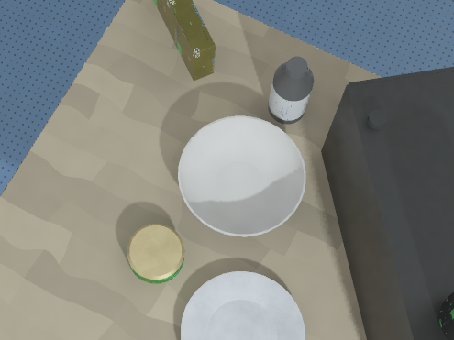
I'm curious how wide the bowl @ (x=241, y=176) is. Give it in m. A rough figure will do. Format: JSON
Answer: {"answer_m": 0.2}
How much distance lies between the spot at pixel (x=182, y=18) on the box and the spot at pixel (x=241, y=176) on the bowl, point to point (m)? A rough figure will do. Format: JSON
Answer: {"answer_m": 0.3}
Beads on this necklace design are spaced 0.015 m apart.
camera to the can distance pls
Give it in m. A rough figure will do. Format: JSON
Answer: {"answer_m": 1.4}
